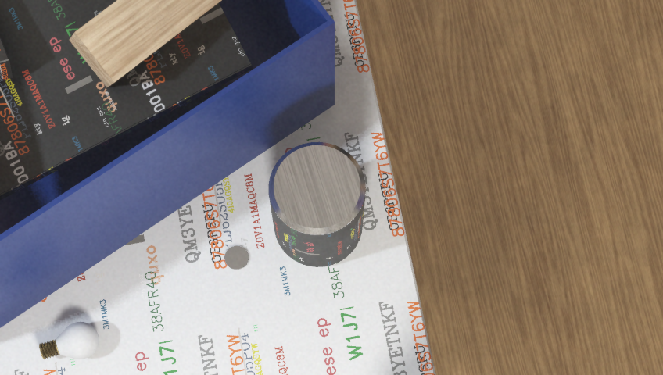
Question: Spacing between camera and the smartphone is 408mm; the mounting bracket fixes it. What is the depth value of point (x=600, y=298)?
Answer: 1838mm, roughly.

